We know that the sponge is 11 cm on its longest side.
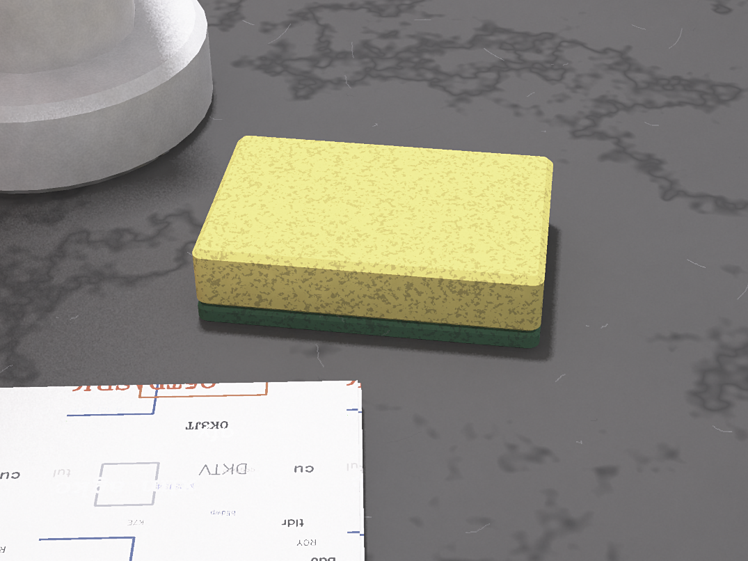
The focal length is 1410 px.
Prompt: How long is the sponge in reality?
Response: 11 cm

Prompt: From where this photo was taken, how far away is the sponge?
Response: 44.9 cm

